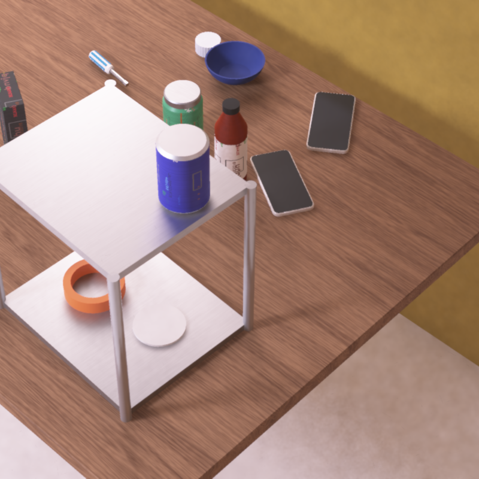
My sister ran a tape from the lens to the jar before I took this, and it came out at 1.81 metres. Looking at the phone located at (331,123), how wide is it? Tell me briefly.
0.06 metres

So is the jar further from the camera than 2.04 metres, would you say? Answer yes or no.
No.

